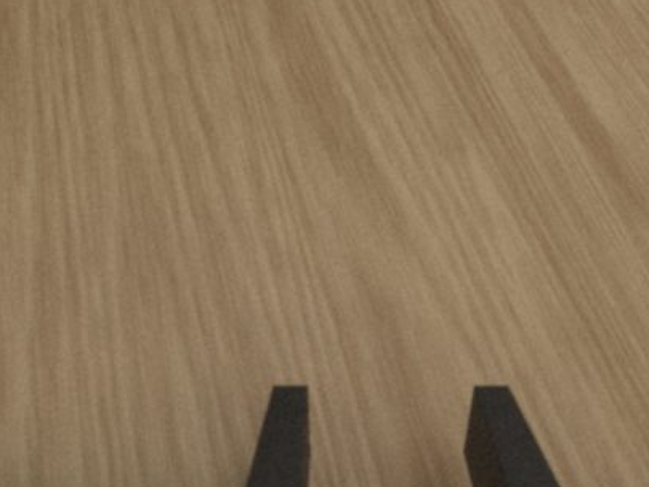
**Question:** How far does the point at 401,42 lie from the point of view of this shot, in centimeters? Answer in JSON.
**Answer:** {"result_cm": 19.2}

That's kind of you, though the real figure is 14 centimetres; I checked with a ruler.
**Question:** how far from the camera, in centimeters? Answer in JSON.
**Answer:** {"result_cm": 14}

